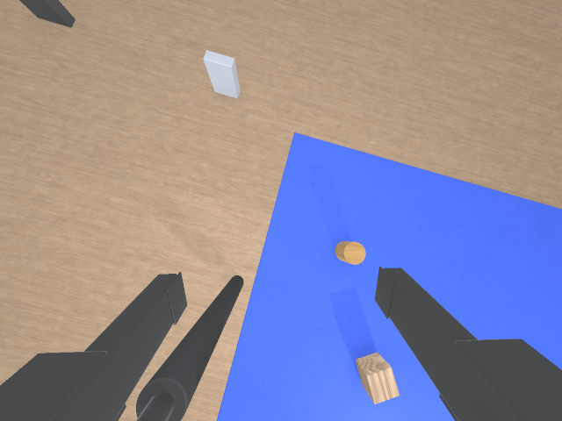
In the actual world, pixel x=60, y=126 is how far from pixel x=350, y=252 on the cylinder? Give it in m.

Approximately 1.987 m.

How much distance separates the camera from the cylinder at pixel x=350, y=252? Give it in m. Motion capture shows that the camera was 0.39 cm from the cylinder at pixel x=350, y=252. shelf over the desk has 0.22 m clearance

About 0.39 m, going by the photo. Is 0.39 cm a typo?

